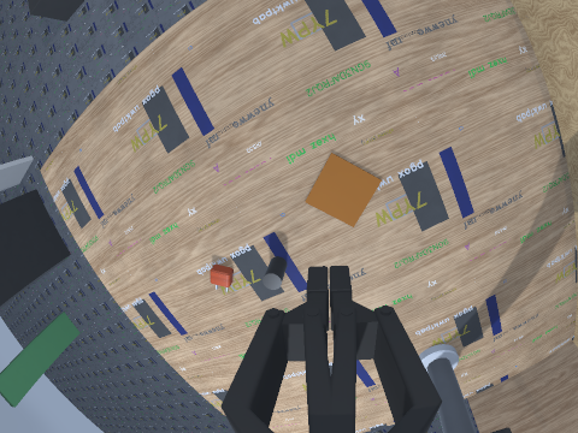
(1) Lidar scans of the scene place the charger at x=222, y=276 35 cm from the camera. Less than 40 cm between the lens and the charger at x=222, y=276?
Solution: Yep
